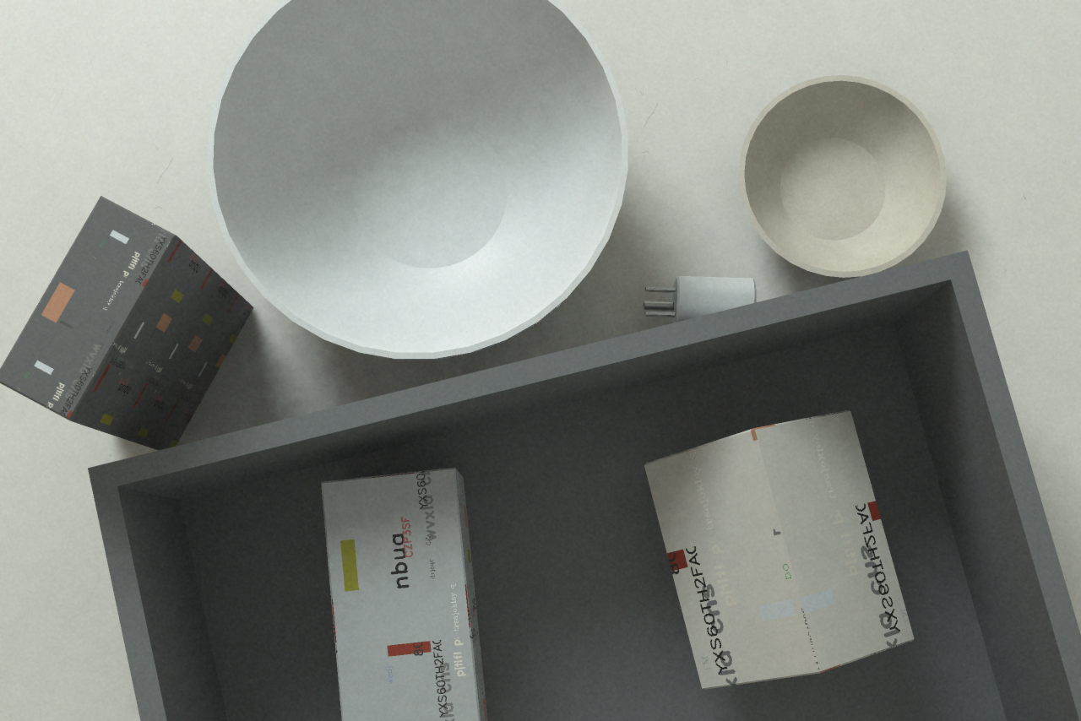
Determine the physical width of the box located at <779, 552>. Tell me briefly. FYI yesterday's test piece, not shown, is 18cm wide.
10.1cm wide.
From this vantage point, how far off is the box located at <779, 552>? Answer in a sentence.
The camera is 69.6cm from the box located at <779, 552>.
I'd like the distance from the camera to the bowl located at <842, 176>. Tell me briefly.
81.9cm from the camera.
